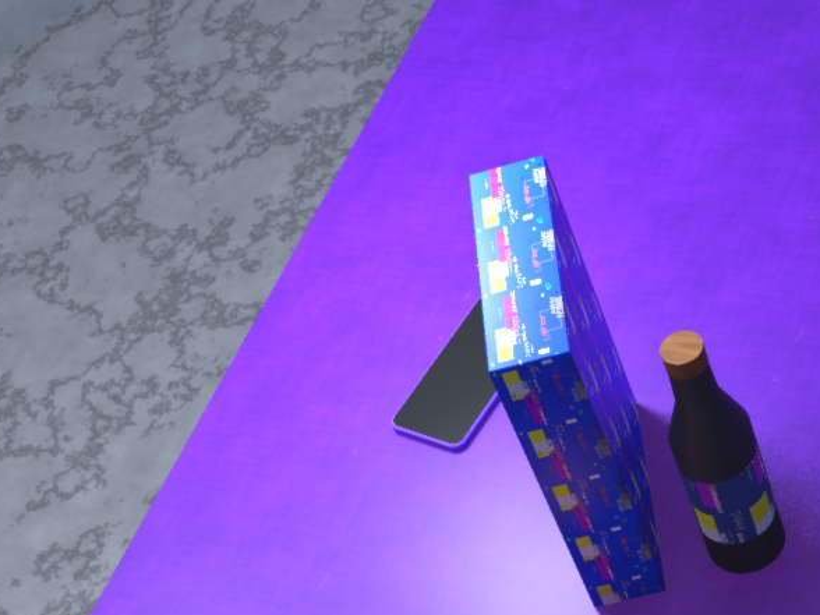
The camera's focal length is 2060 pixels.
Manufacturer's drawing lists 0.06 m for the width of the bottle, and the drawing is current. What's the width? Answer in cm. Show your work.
Actual size = 6.0 cm, as given
There's nothing to calculate: the width is 6.0 cm.
